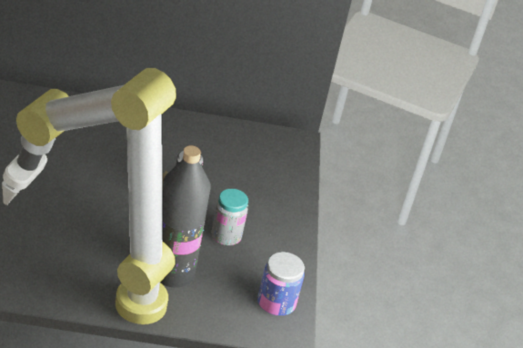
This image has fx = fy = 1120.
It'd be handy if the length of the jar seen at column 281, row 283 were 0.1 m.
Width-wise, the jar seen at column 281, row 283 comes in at 0.07 m.
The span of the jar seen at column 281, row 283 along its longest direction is 0.12 m.
